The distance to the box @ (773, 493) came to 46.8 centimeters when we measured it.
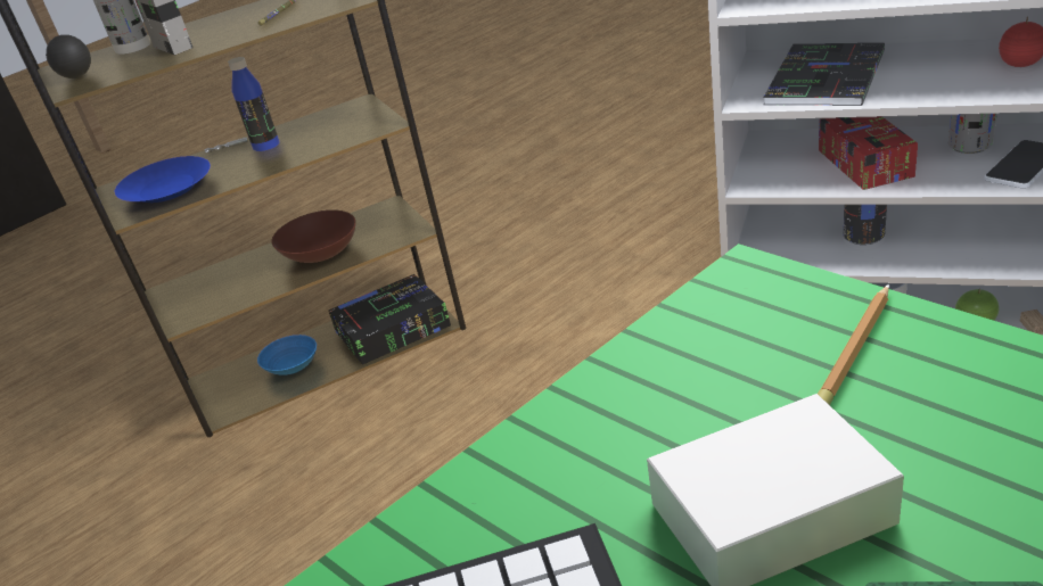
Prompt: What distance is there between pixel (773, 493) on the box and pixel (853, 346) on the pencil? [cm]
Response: 15.7

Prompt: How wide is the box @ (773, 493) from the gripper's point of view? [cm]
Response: 10.4

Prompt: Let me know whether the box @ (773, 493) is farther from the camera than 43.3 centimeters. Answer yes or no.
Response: Yes.

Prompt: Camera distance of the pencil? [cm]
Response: 58.3

